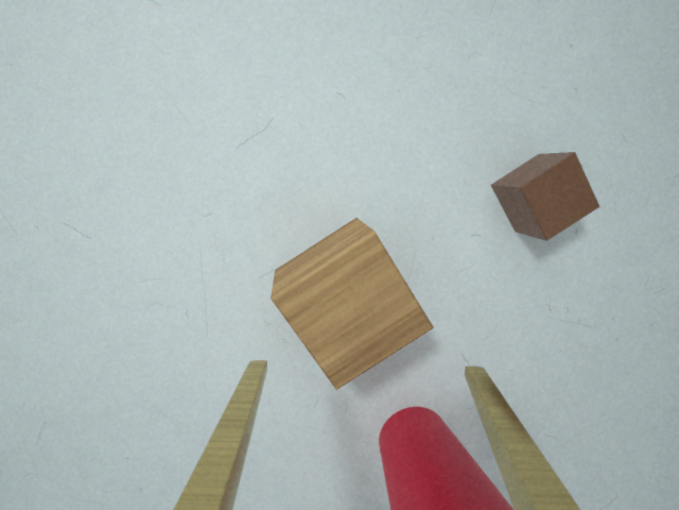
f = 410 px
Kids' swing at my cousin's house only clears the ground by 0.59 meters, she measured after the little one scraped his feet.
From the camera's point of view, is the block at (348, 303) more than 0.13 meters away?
yes

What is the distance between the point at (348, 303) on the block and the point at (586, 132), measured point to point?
approx 0.18 meters

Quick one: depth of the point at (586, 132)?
About 0.25 meters.

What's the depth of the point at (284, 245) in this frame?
That's 0.24 meters.

